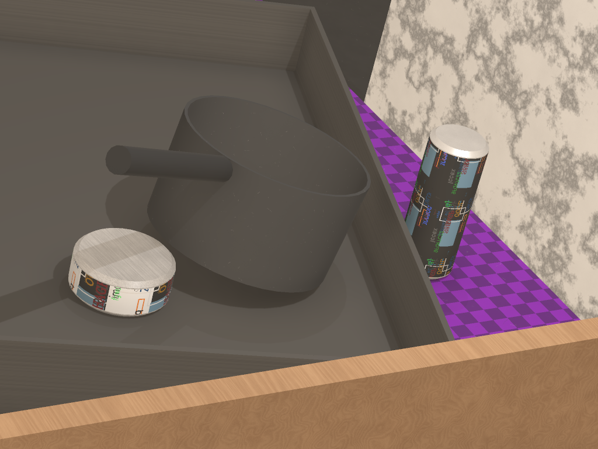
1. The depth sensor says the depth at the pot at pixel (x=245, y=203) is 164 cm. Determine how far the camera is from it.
164 cm.
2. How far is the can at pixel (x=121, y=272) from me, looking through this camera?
163 cm.
